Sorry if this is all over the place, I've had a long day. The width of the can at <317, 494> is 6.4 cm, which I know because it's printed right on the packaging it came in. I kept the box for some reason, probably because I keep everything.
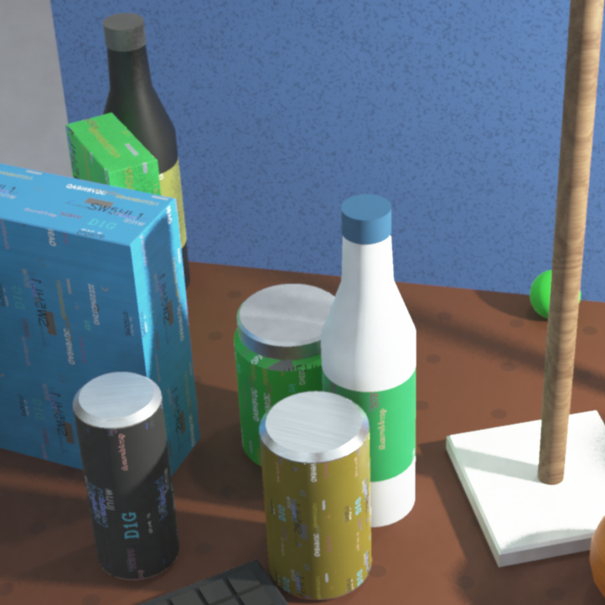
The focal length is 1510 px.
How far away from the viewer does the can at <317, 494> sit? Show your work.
Physical size = 6.4 cm (given)
Opposite edges: (264, 496), (369, 494)
Size in the image = √((369 - 264)² + (496 - 494)²) = 105 px
Distance = focal length × physical size / size in the image = 1510 × 6.4 / 105 = 92.0 cm
